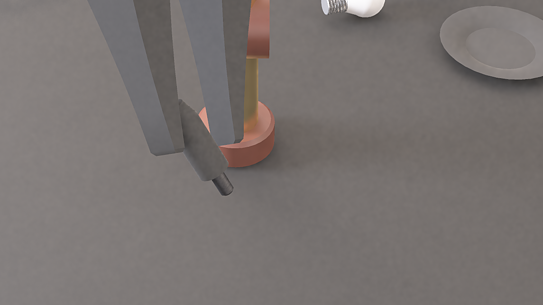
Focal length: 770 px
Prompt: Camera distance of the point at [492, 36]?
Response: 0.961 metres

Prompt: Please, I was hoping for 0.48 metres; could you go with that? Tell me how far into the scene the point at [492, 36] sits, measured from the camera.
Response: 0.961 metres

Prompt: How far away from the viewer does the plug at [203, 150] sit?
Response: 0.279 metres

